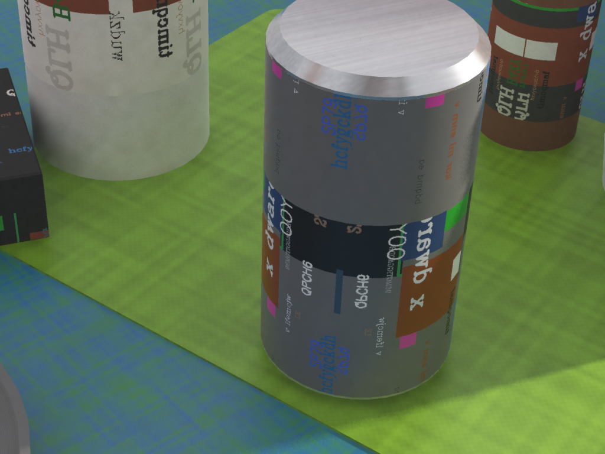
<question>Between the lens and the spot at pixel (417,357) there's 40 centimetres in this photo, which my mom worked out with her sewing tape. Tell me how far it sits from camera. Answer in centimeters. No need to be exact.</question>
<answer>The depth is 40 centimetres.</answer>
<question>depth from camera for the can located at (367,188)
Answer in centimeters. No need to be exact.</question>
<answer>35 centimetres.</answer>
